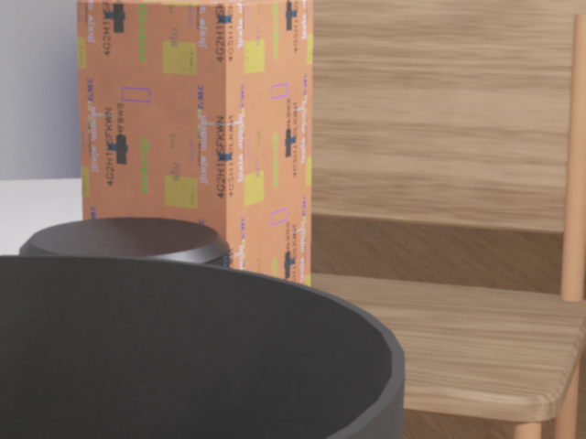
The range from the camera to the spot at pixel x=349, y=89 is 167.2 cm.
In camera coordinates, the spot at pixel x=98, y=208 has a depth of 50.8 cm.
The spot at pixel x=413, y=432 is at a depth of 242.6 cm.
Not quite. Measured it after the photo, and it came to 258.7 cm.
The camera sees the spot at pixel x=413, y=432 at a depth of 258.7 cm.
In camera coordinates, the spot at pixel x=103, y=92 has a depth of 53 cm.
